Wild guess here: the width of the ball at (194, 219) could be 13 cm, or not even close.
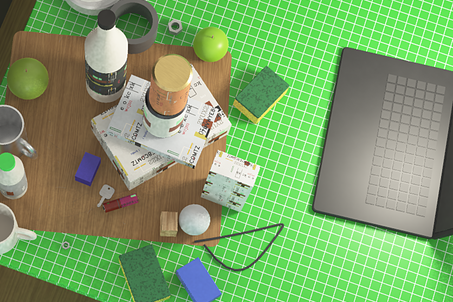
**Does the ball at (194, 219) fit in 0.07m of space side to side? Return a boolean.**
True

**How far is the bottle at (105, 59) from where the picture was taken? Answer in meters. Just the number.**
1.82

